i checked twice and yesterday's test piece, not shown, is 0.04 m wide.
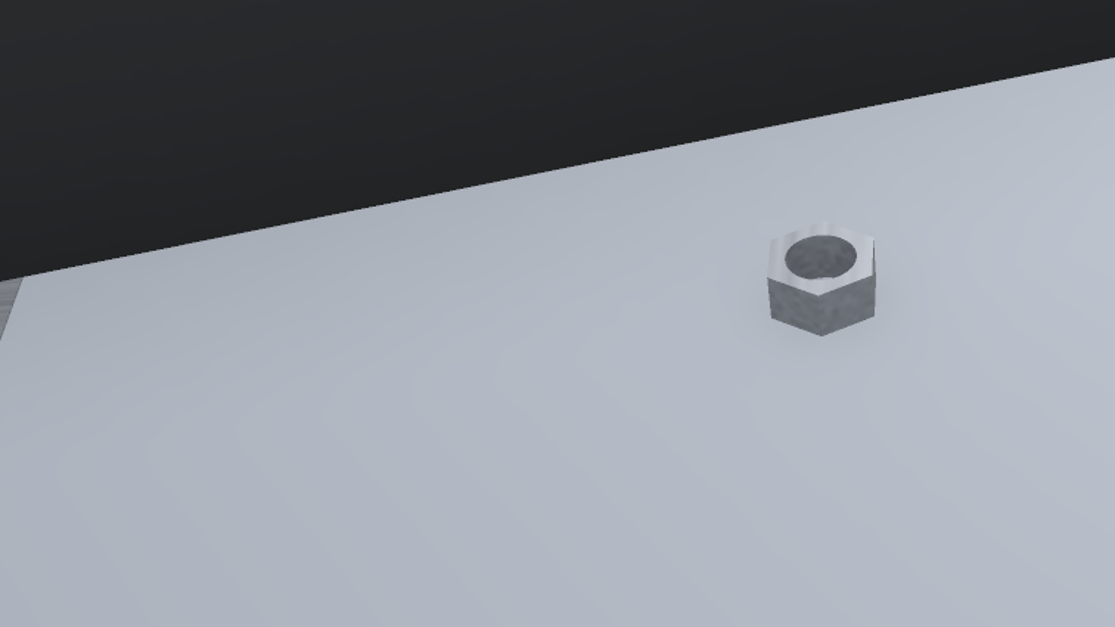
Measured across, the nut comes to 0.013 m.
